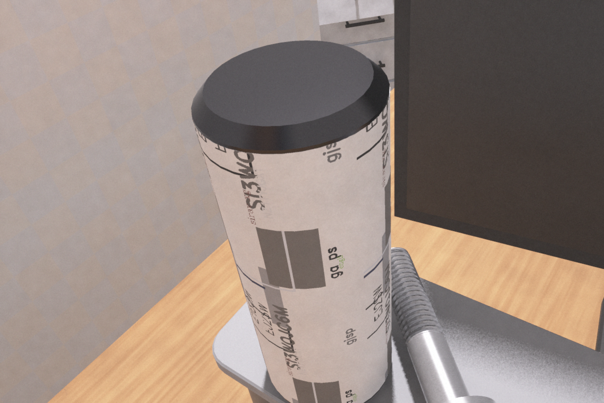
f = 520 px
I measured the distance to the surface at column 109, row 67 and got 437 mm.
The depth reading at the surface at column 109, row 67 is 437 mm.
